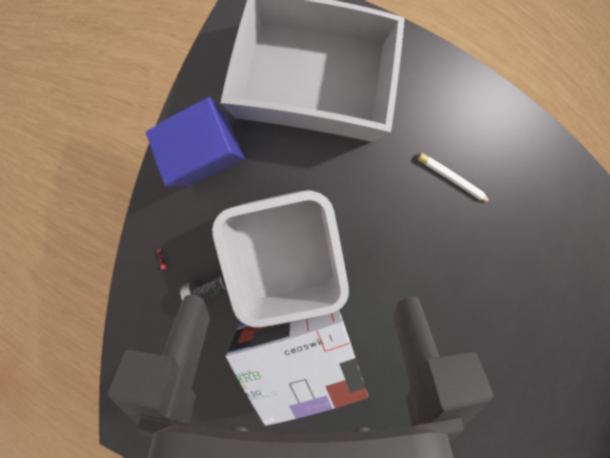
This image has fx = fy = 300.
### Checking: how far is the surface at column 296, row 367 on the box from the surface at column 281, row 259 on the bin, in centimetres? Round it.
11

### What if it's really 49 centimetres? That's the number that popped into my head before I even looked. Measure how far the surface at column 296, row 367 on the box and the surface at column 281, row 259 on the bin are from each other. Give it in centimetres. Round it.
11

